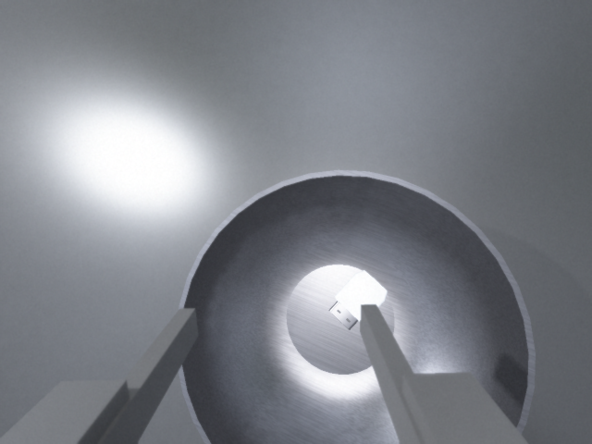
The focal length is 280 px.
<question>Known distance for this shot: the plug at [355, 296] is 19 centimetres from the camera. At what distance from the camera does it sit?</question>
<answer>The depth is 19 centimetres.</answer>
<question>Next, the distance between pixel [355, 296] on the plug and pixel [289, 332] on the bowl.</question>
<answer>It comes to 5.4 centimetres.</answer>
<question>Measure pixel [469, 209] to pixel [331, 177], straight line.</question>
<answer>Straight line: 10.7 centimetres.</answer>
